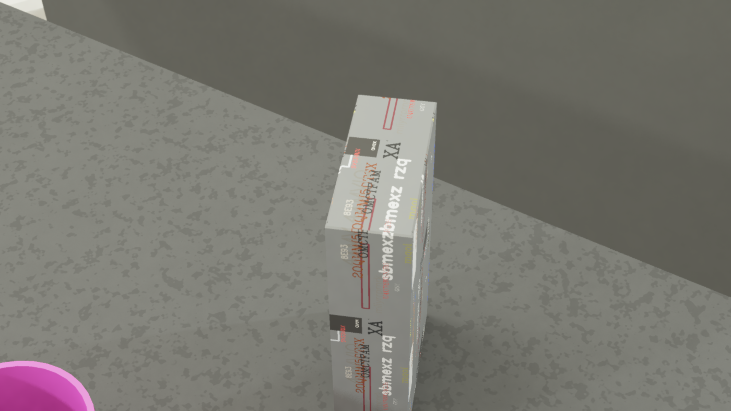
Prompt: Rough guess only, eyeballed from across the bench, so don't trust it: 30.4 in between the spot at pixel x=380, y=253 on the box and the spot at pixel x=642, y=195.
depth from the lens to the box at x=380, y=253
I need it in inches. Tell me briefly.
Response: It's 20 in away.

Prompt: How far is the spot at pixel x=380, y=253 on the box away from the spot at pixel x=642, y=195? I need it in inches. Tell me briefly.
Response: Around 22.6 in.

